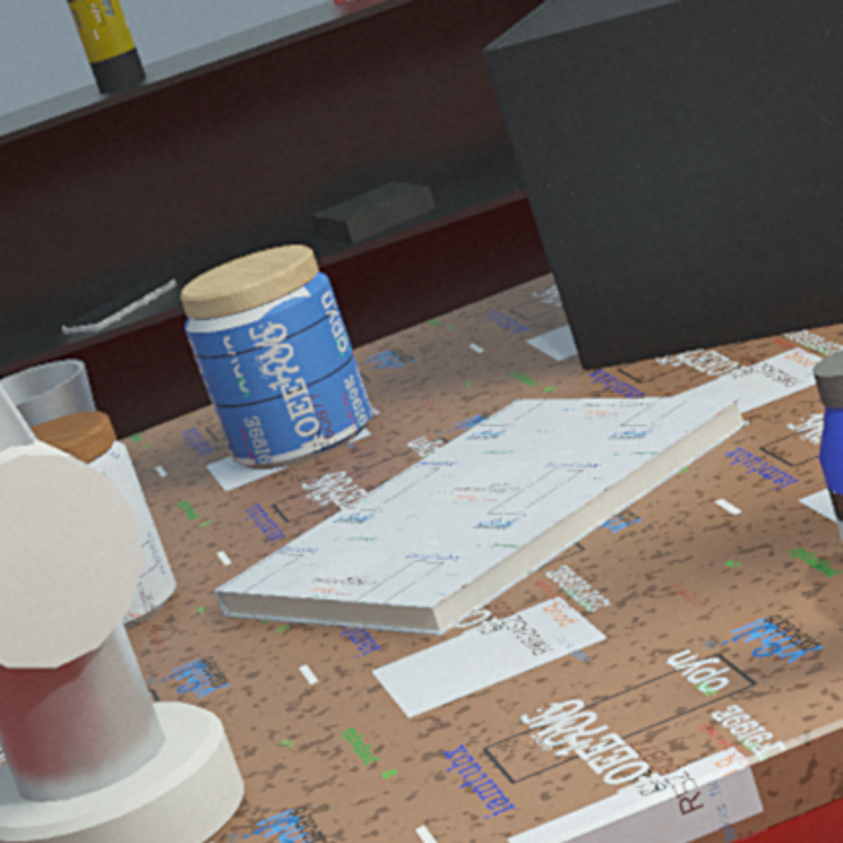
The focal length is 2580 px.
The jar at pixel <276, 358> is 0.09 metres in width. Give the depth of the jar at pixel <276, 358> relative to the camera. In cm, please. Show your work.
Actual size ≈ 9.0 cm (given)
Opposite edges: (204, 384), (347, 334)
Size in the image = sqrt((347 - 204)^2 + (384 - 334)^2) = 151 px
Depth = focal length * actual size / size in the image = 2580 * 9.0 / 151 = 153.8 cm
